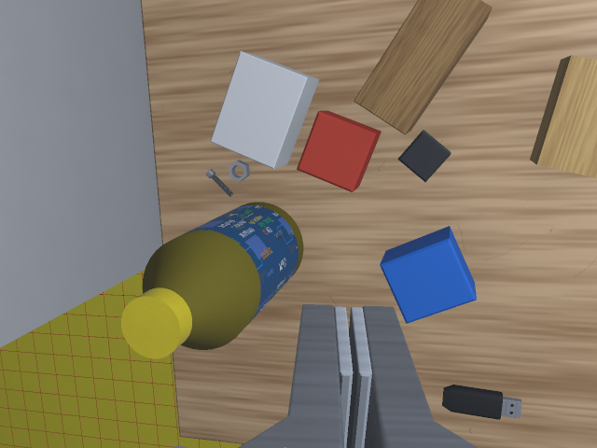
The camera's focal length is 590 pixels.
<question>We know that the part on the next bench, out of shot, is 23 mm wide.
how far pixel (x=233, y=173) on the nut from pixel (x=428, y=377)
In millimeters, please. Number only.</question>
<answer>196</answer>
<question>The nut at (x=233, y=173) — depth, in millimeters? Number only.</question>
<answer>415</answer>
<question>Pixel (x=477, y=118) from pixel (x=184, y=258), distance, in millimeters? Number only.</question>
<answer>203</answer>
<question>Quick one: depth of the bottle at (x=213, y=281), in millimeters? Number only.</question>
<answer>292</answer>
